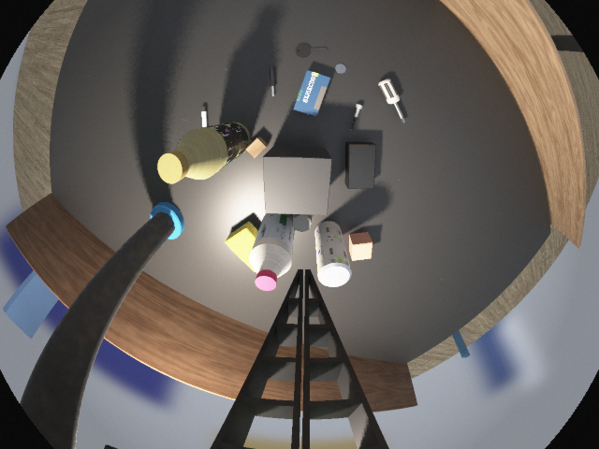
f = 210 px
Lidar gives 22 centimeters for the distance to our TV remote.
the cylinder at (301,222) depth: 34.8 centimeters.
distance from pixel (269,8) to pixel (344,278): 47.2 centimeters.
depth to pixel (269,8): 20.9 centimeters.
